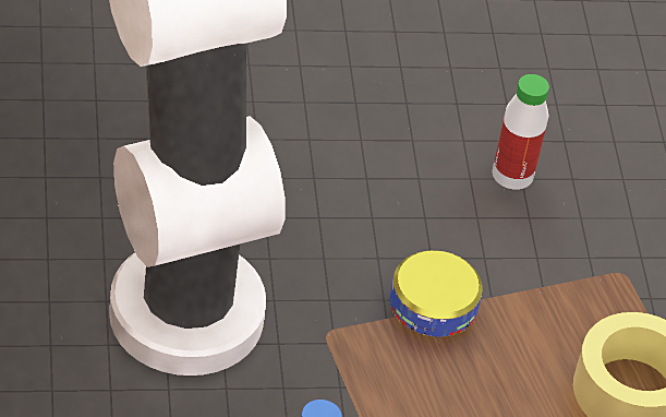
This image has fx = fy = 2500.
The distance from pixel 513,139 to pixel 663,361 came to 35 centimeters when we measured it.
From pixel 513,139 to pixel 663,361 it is 35 centimeters.
